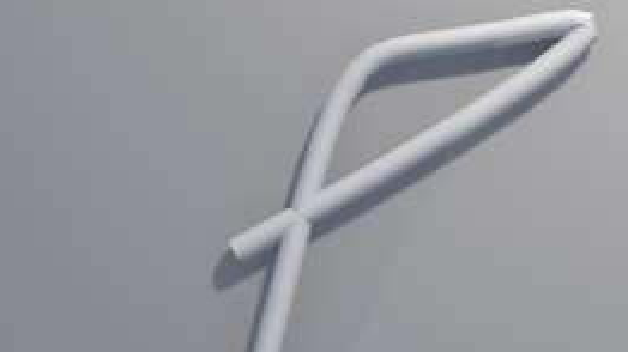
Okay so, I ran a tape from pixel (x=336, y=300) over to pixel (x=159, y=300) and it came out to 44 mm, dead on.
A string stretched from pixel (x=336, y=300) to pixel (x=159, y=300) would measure 44 mm.
